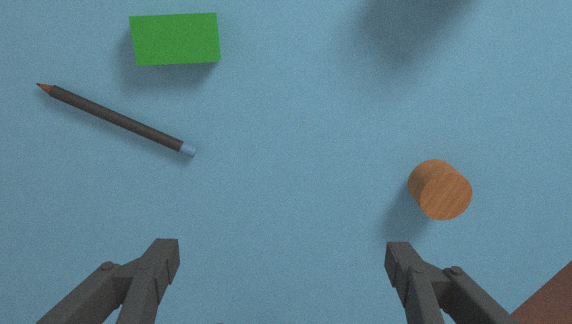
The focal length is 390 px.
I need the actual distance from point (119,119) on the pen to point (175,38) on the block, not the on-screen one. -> 3.3 inches
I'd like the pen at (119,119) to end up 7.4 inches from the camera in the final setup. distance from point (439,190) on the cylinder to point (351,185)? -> 2.9 inches
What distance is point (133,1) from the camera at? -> 11.3 inches
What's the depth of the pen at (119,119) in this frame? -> 12.2 inches
